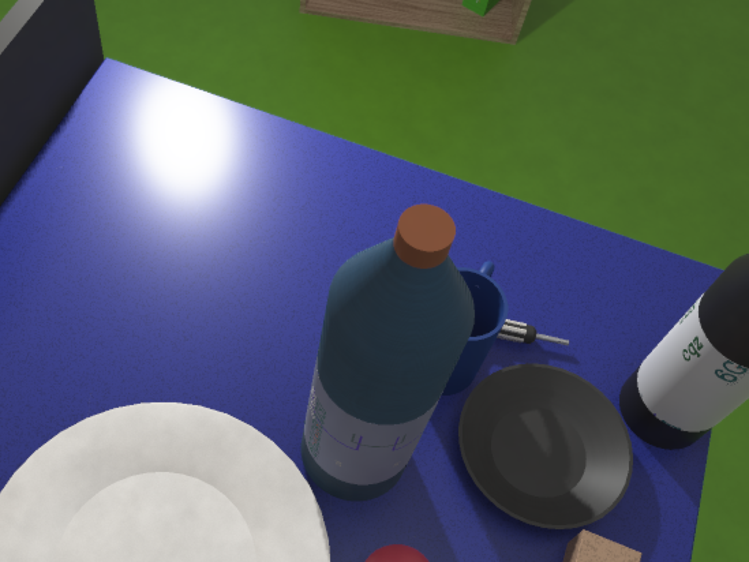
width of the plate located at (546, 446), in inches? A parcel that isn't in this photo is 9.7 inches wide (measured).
~5.6 inches
